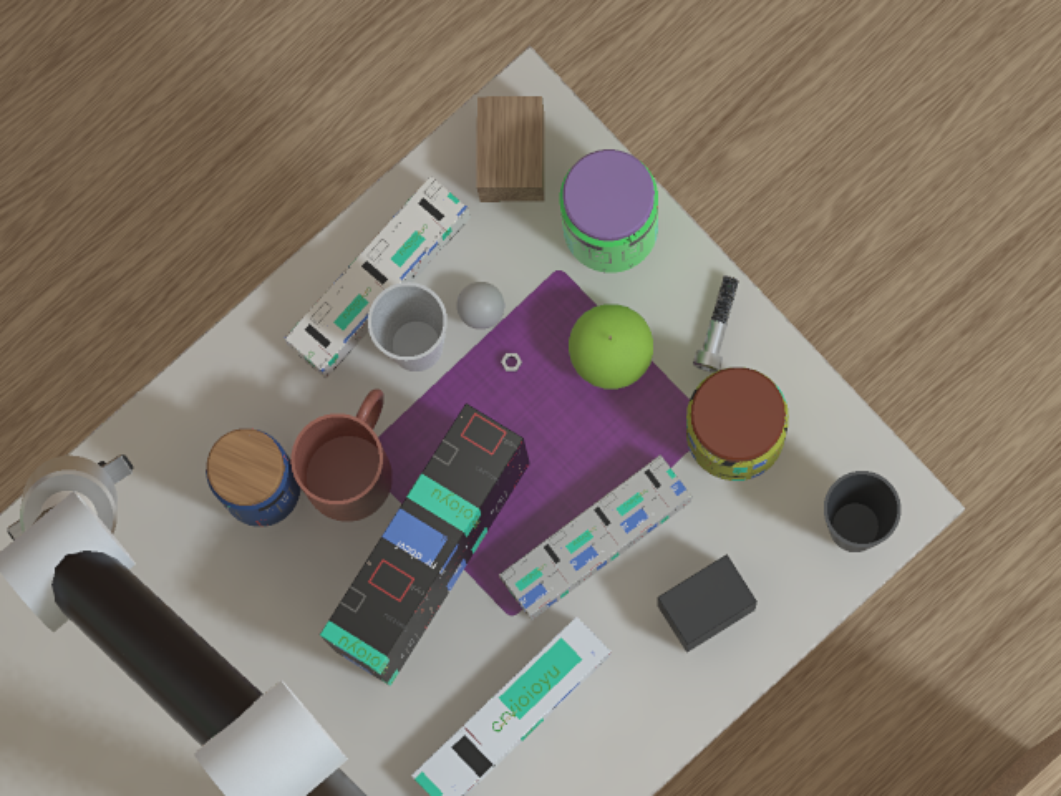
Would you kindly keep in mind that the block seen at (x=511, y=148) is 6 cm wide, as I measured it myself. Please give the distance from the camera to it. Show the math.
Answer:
True span = 6.0 cm (from the question)
Opposite edges: (478, 149), (542, 149)
Apparent span = 542 − 478 = 64 px
Focal length ≈ 3450 px
Distance = focal length × true span ÷ apparent span = 3450 × 6.0 ÷ 64 = 323.4 cm
